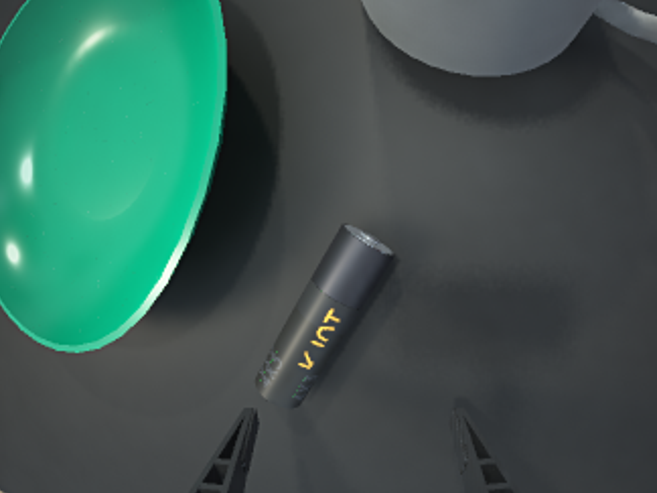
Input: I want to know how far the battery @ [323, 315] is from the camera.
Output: 131 millimetres.
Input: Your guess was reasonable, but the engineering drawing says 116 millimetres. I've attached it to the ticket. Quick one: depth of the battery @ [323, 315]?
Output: 116 millimetres.
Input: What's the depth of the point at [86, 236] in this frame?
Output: 160 millimetres.
